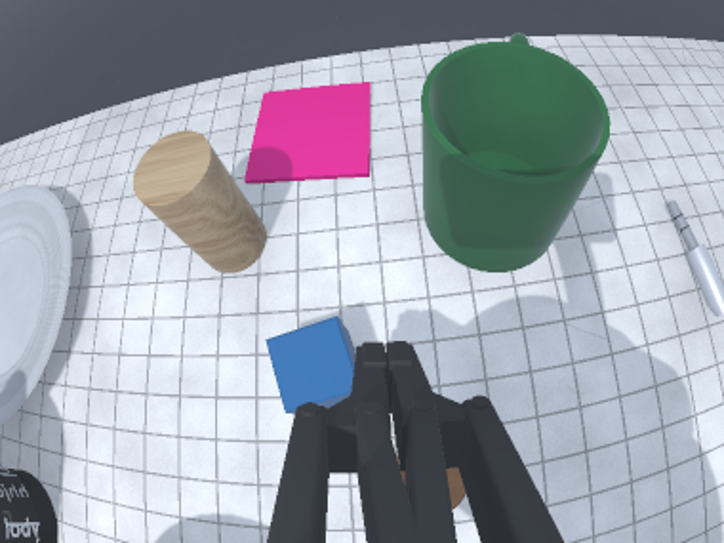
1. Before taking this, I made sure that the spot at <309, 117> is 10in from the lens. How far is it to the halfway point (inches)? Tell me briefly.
It works out to 5in.
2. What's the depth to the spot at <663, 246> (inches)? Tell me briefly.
The camera depth at the spot at <663, 246> is 7.6in.
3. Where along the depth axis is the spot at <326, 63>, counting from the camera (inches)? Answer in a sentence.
Relative to the camera, the spot at <326, 63> sits at a depth of 10.9in.
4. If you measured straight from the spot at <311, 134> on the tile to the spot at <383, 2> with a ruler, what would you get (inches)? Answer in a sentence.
Measured point to point, the spot at <311, 134> on the tile and the spot at <383, 2> are 55in apart.
